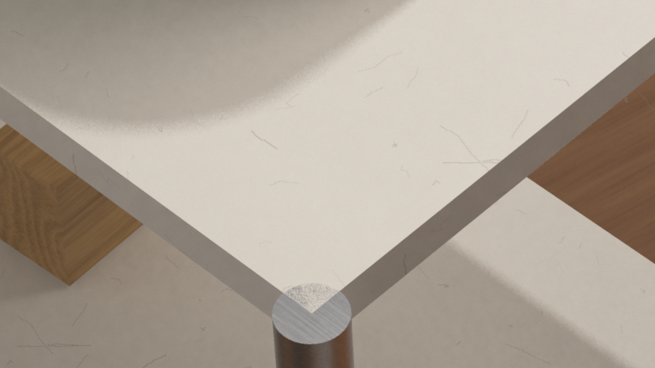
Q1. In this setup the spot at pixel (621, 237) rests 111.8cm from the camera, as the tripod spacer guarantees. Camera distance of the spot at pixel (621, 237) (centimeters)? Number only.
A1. 111.8

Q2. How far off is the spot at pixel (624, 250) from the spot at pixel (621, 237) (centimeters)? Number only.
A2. 2

